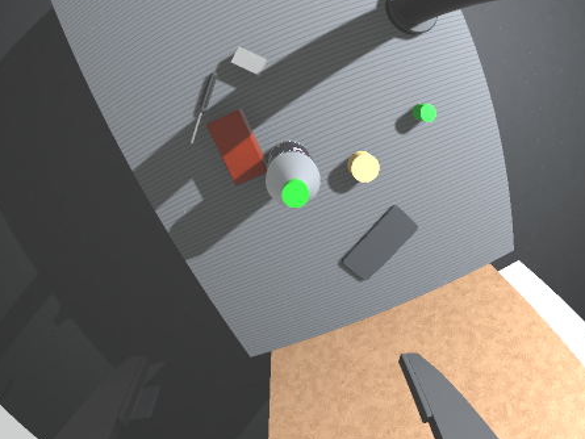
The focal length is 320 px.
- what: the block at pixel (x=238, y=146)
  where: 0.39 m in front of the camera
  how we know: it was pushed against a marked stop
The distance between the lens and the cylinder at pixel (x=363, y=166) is 0.421 m.
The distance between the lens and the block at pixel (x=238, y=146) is 0.39 m.
